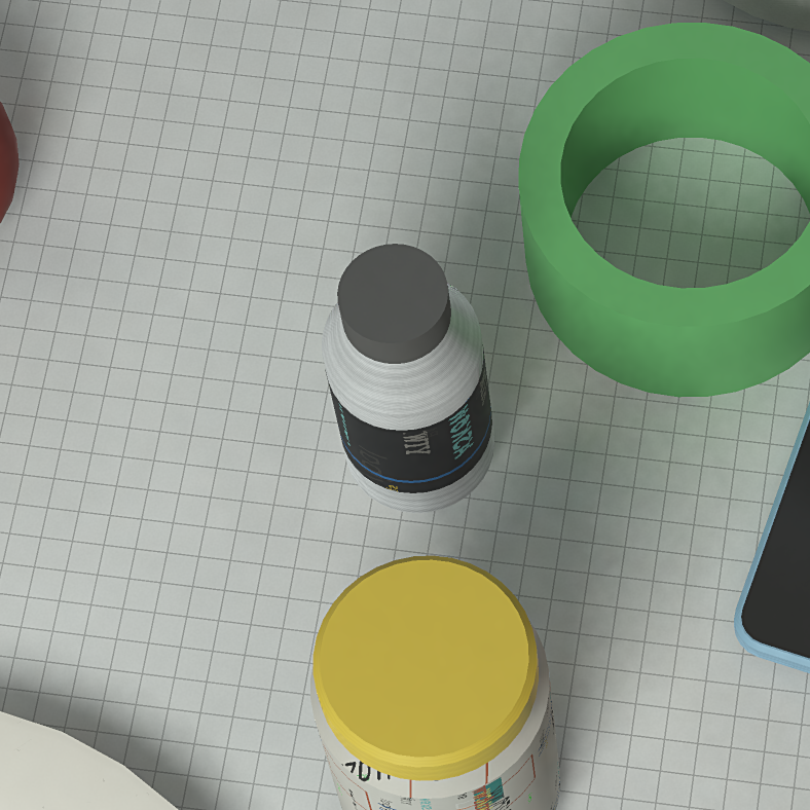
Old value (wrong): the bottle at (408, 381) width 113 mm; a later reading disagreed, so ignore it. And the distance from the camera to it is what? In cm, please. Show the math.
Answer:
Real size ≈ 4.3 cm
Endpoints: (331, 394), (484, 361)
Size in pixels = sqrt((484 - 331)^2 + (394 - 361)^2) = 157 px
Focal length ≈ 3350 px
Depth = focal length * real size / size in pixels = 3350 * 4.3 / 157 = 91.8 cm
